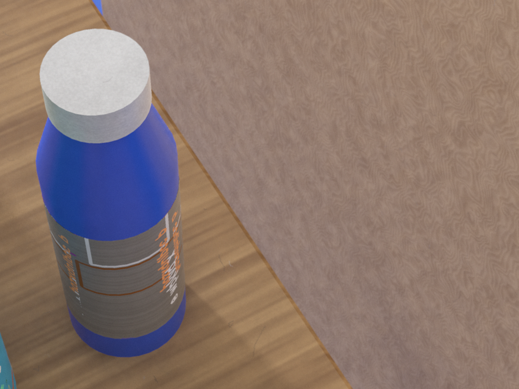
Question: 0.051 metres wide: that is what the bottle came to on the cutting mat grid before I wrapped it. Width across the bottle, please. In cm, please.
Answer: For the bottle, the width is 5.1 centimetres.

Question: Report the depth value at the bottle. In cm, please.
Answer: In camera coordinates, the bottle has a depth of 45.1 centimetres.

